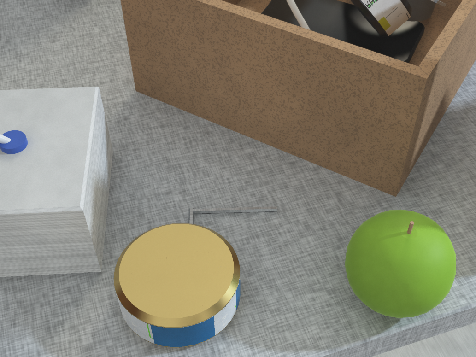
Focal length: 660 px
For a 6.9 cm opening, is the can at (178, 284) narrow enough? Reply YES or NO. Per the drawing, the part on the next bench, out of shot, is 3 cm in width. NO
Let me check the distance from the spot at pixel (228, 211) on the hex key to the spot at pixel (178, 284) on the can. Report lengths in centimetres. 10
